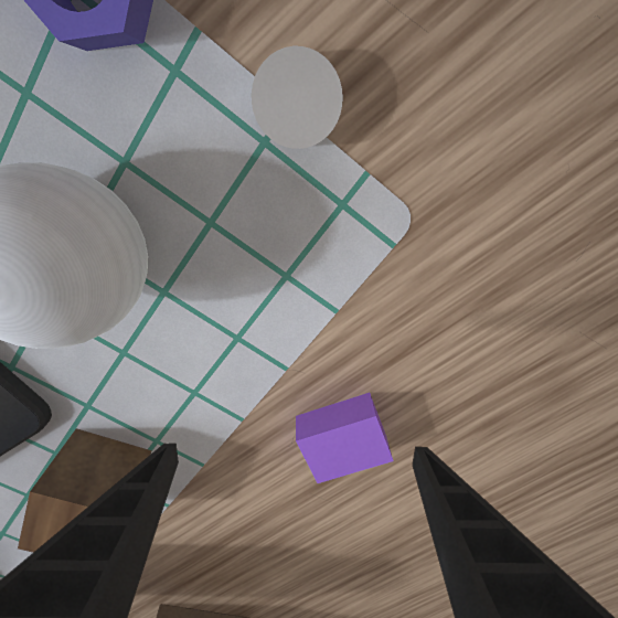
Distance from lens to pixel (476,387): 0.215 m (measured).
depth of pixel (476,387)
0.215 m

